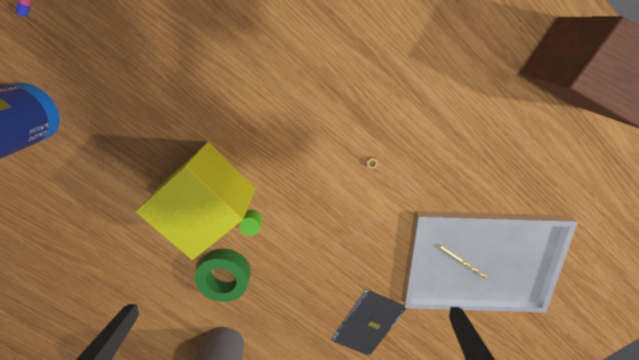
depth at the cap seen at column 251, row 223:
359 mm
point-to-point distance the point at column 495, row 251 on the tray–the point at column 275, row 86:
277 mm
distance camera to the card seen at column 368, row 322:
428 mm
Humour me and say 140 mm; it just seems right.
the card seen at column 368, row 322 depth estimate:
428 mm
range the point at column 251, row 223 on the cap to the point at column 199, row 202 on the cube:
71 mm
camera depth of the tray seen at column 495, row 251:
385 mm
